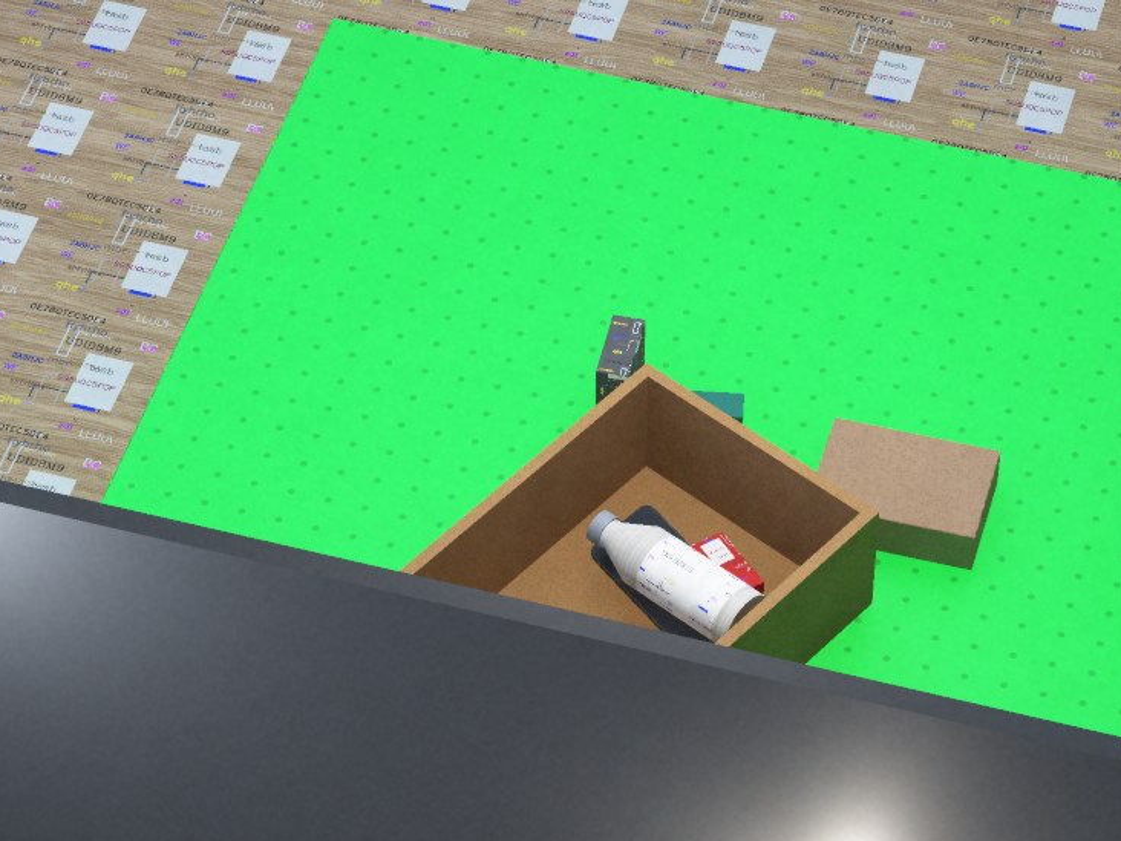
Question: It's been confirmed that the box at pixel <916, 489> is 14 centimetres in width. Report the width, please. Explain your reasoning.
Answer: Physical size ≈ 14.0 cm, as given
So the width is 14.0 cm.
